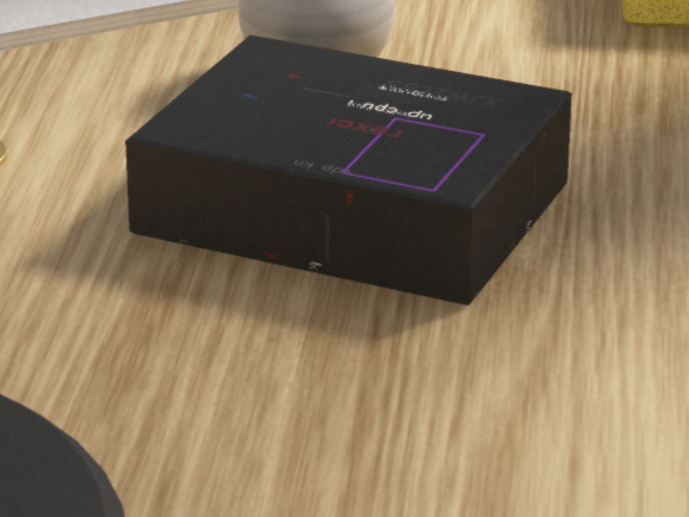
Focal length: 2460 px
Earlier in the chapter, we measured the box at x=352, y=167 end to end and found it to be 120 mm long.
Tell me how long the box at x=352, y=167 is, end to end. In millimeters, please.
120 mm
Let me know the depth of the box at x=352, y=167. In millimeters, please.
Approx. 667 mm
